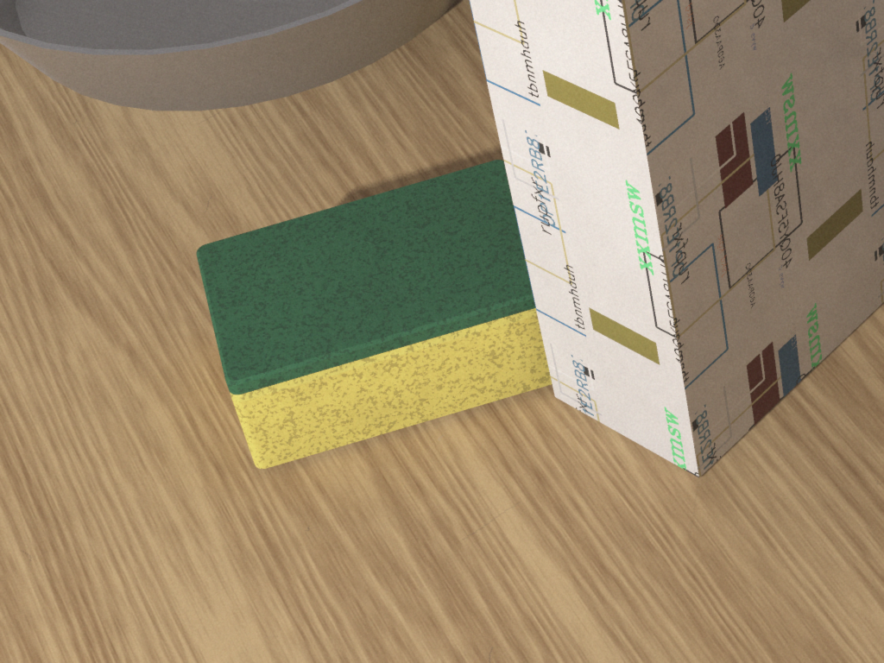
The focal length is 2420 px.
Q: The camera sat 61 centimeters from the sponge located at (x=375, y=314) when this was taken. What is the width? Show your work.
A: Distance ≈ 61.0 cm (from the question)
Edge pixels: (221, 360), (528, 271)
Span in pixels = √((528 - 221)² + (360 - 271)²) = 320 px
True span = distance · span in pixels / focal length = 61.0 · 320 / 2420 = 8.1 cm
